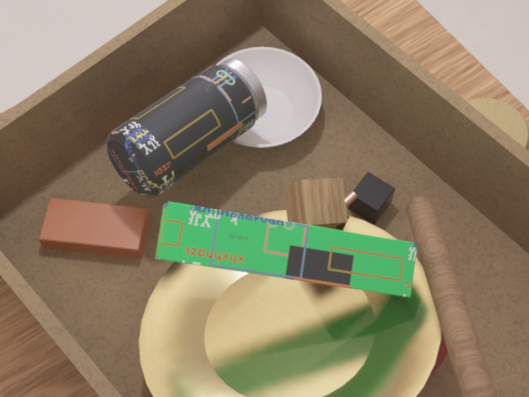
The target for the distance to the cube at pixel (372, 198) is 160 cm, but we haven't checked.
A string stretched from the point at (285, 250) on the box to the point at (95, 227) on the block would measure 23 cm.
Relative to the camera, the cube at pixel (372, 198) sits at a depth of 76 cm.
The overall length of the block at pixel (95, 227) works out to 10 cm.
